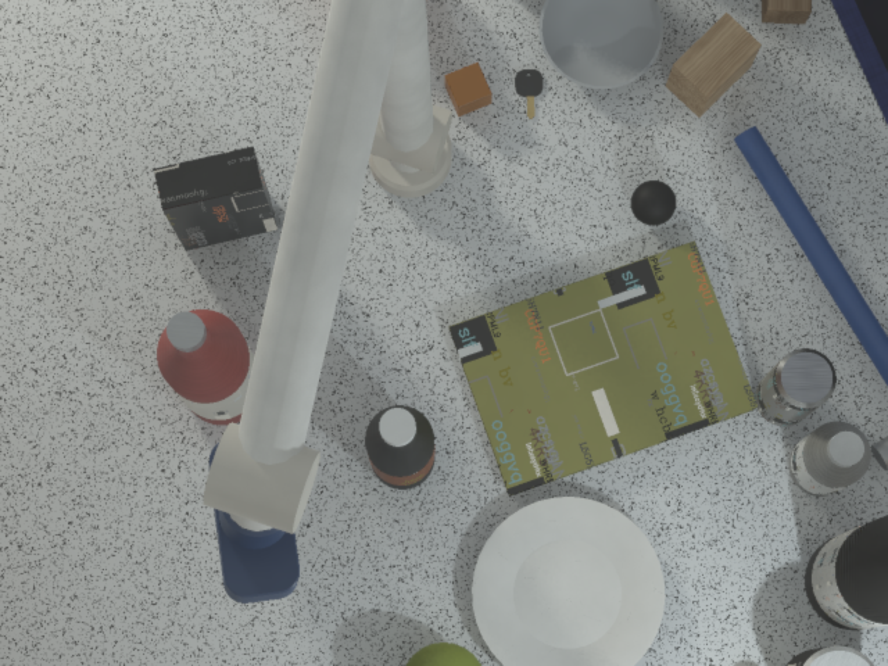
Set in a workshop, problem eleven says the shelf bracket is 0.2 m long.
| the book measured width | 0.17 m. |
